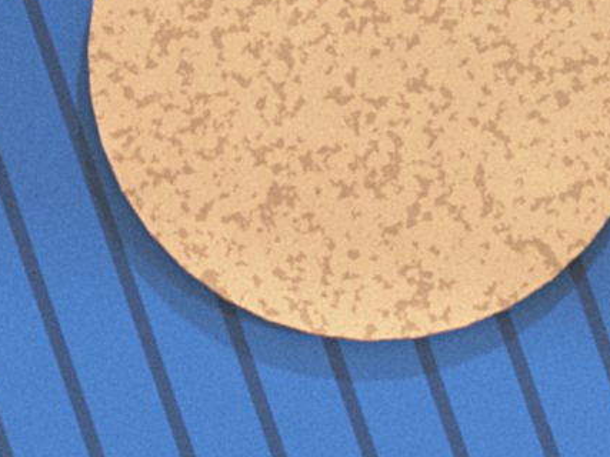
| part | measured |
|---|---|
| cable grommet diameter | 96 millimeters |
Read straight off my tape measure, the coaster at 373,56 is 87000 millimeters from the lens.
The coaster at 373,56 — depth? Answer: It looks closer to 794 millimeters, so I'd double-check that 87000 millimeters.
